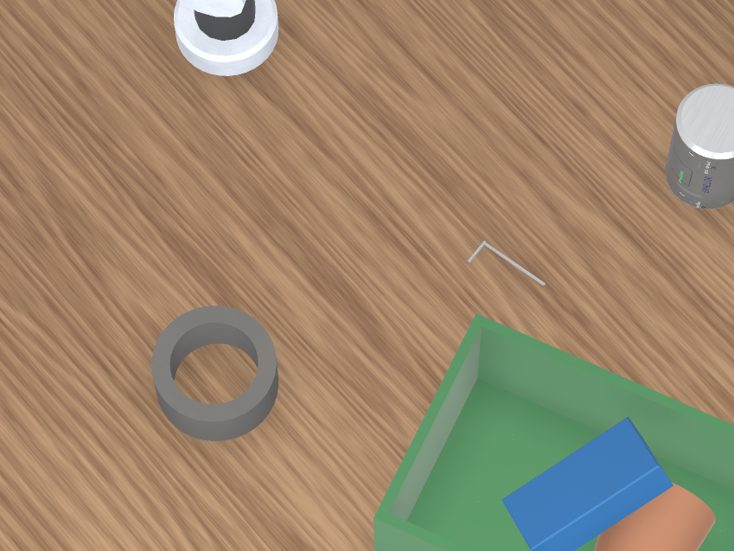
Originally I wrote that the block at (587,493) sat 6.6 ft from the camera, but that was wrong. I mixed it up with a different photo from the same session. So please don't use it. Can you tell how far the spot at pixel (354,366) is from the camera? 7.9 ft
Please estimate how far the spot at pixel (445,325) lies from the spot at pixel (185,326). 0.8 ft
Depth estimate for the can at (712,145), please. 7.8 ft
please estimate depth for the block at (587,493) 7.3 ft
